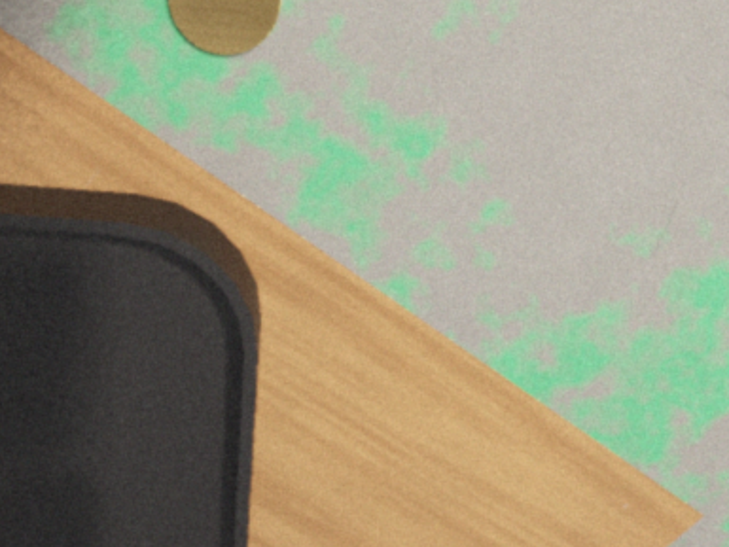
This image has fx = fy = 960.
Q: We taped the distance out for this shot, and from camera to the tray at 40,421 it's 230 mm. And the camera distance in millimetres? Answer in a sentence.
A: Seen from the camera, the tray at 40,421 lies at a depth of 230 mm.
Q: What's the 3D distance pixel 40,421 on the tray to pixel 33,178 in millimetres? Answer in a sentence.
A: The vector from pixel 40,421 on the tray to pixel 33,178 has a length of 61 mm.
